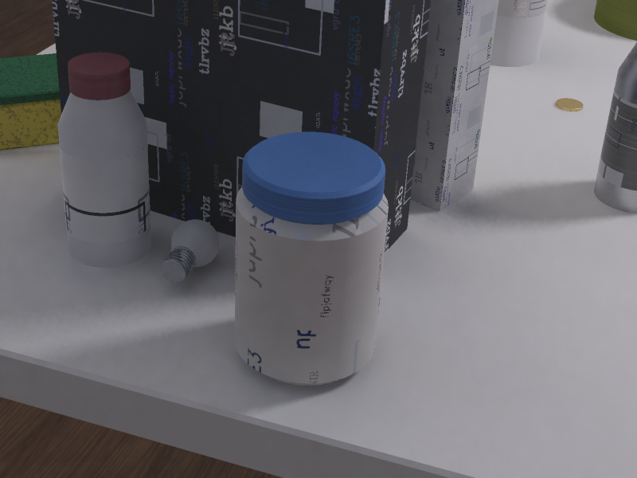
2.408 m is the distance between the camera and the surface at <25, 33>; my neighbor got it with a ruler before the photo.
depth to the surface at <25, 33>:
2.408 m.
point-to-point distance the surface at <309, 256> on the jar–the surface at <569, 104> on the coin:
0.307 m.
